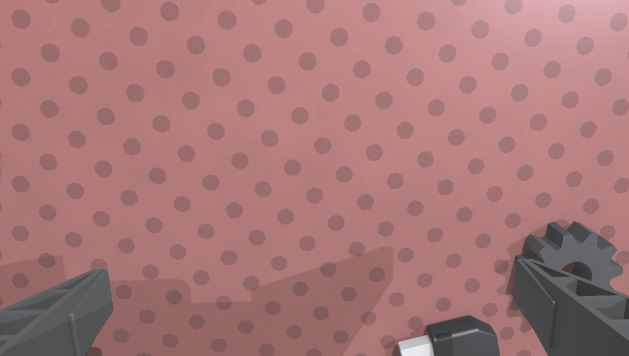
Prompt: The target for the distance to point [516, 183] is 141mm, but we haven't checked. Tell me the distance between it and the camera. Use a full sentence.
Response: Measured from the camera, point [516, 183] is 179mm away.

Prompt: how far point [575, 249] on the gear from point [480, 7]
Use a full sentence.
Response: The straight-line distance between point [575, 249] on the gear and point [480, 7] is 82mm.

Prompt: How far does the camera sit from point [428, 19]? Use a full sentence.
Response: Seen from the camera, point [428, 19] lies at a depth of 163mm.

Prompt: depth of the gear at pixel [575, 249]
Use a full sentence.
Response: The depth at the gear at pixel [575, 249] is 174mm.

